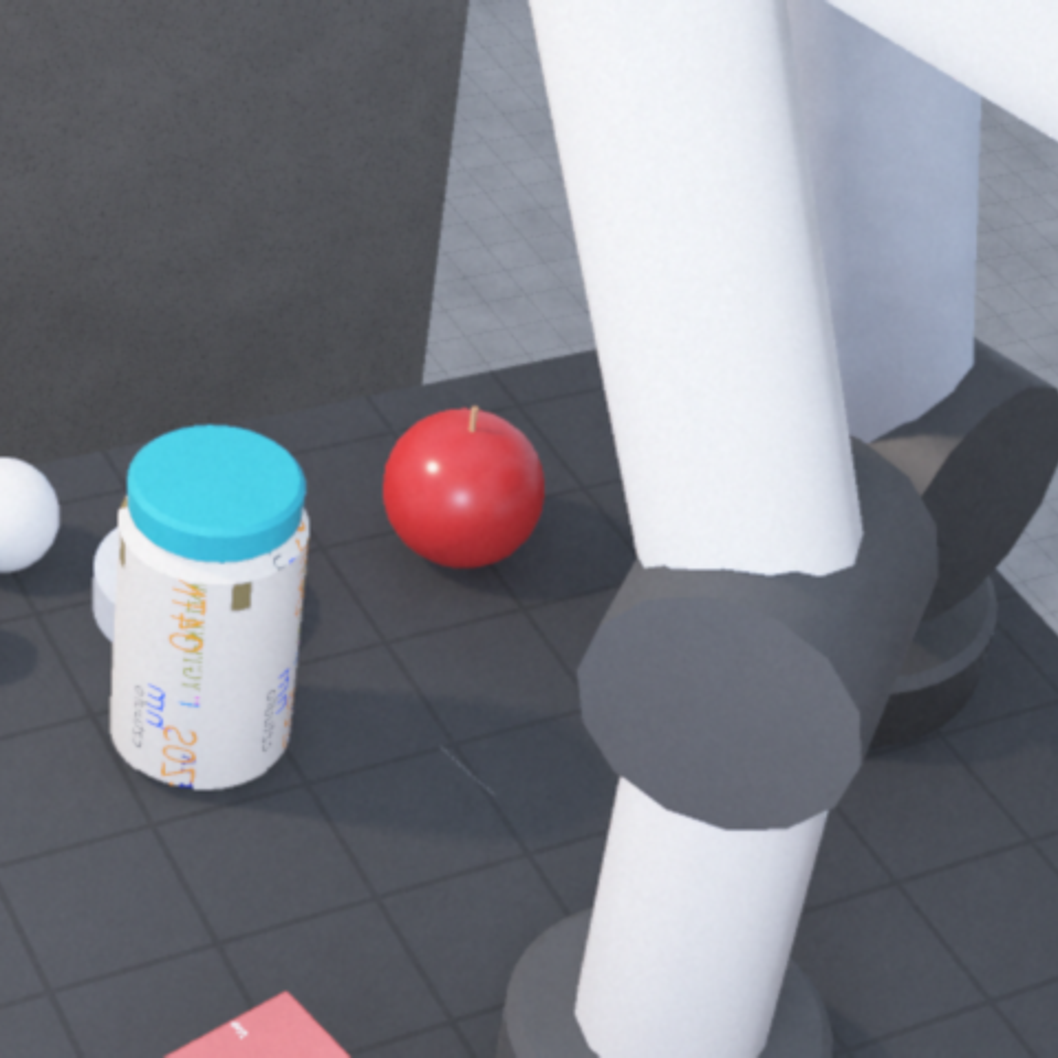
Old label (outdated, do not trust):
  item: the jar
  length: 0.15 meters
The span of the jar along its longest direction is 0.13 meters.
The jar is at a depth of 0.92 meters.
